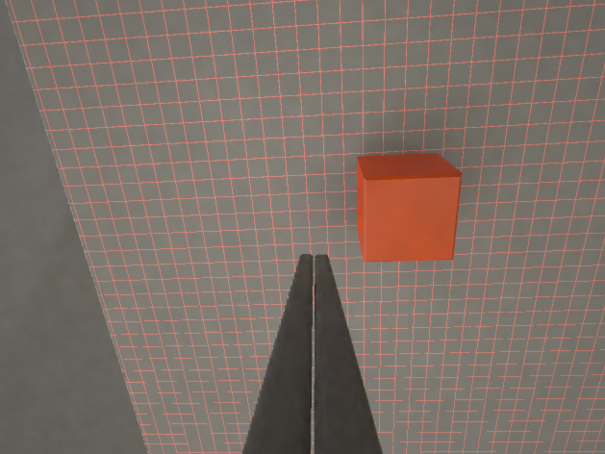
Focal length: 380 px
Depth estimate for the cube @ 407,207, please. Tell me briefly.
It's 15.5 cm away.
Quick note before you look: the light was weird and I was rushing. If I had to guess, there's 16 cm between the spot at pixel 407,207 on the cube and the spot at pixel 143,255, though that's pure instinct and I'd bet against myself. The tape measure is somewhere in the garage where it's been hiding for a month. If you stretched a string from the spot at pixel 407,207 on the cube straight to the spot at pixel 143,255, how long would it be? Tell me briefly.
Approximately 14.6 cm.
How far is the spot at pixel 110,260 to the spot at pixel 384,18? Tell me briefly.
roughly 18.8 cm
